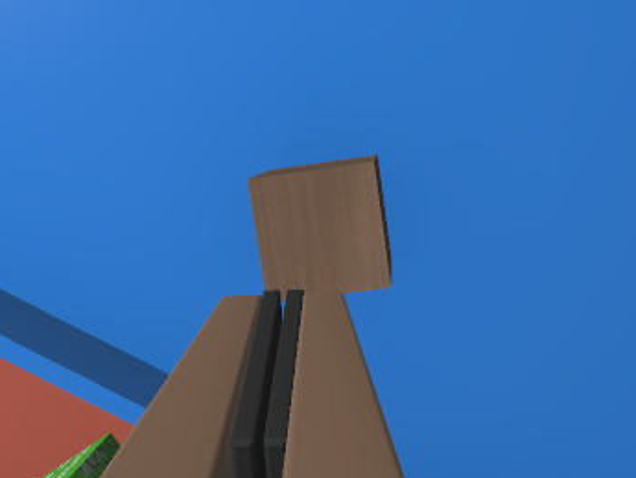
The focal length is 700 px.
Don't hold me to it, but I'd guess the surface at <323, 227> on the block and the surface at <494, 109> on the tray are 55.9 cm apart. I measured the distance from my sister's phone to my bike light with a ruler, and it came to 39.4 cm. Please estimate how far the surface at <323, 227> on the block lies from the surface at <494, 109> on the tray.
5.4 cm

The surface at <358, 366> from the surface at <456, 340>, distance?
10.6 cm

